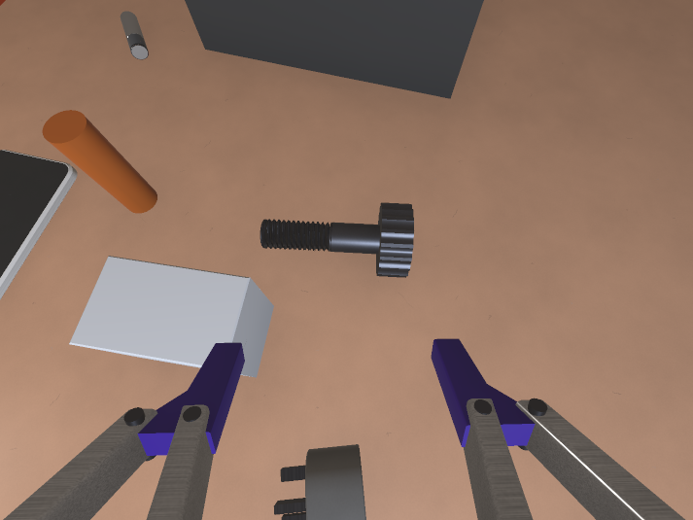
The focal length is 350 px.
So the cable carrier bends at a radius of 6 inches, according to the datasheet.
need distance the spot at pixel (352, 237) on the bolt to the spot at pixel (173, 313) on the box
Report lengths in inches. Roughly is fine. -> Approximately 4 inches.
